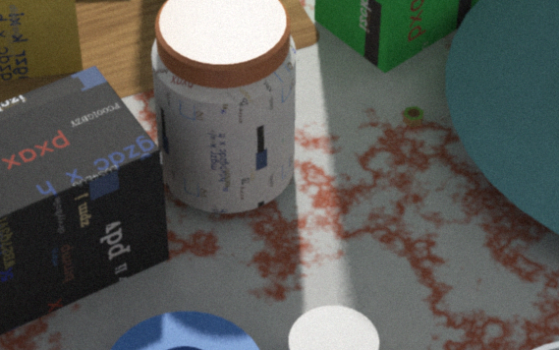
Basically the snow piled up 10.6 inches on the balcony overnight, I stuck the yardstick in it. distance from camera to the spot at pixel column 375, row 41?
33.3 inches.
